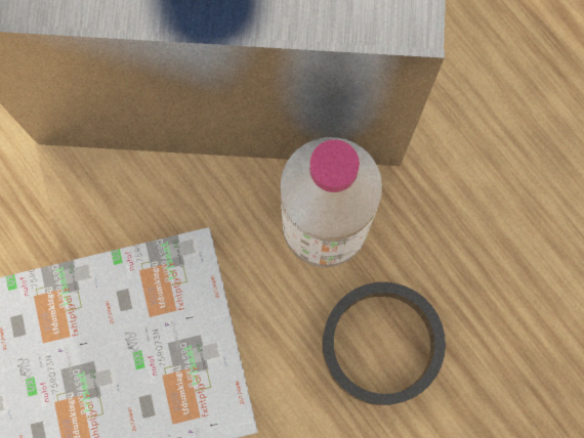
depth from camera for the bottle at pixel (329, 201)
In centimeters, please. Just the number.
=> 60.3
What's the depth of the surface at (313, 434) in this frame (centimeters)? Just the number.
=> 72.8
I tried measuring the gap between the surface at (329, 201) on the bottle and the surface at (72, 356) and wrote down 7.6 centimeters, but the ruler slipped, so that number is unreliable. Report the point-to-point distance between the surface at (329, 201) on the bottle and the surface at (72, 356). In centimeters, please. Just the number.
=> 25.4
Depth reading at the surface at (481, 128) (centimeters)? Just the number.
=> 77.8
